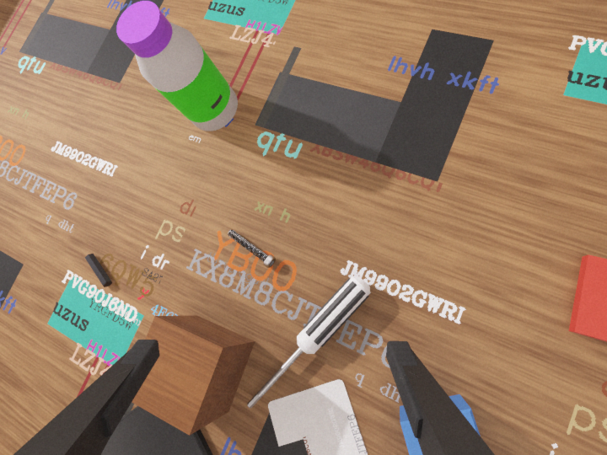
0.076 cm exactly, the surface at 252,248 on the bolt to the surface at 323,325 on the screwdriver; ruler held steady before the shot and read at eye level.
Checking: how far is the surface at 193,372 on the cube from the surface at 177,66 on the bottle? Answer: 0.191 m
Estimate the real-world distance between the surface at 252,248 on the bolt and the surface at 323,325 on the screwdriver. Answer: About 0.076 m, going by the photo. Is 0.076 cm a typo?
